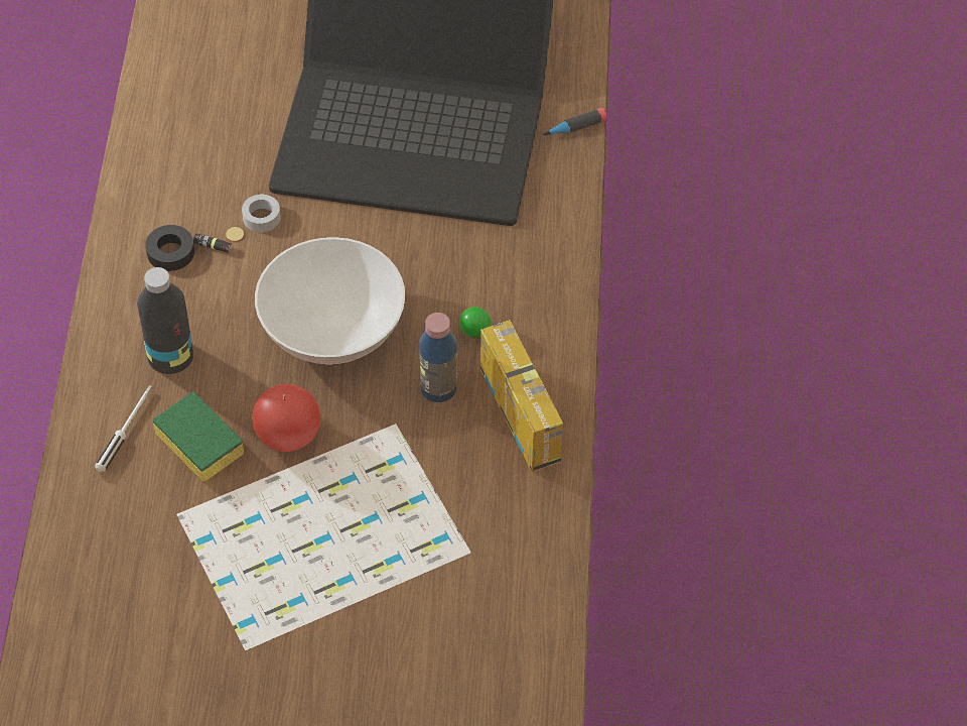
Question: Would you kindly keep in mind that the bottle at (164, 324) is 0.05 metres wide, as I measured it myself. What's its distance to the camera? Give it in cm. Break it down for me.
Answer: True span = 5.0 cm (from the question)
Endpoints: (141, 324), (186, 316)
Span in the image = √((186 − 141)² + (324 − 316)²) = 46 px
Focal length ≈ 2280 px
Distance from the camera = focal length × true span / span in the image = 2280 × 5.0 / 46 = 247.8 cm
